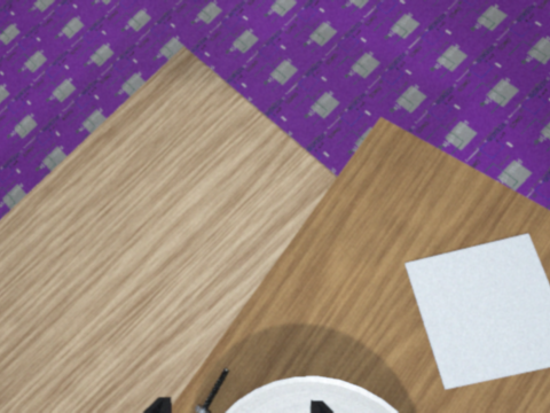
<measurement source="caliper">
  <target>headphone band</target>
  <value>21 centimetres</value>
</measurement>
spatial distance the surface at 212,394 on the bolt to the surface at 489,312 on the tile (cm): 23.7
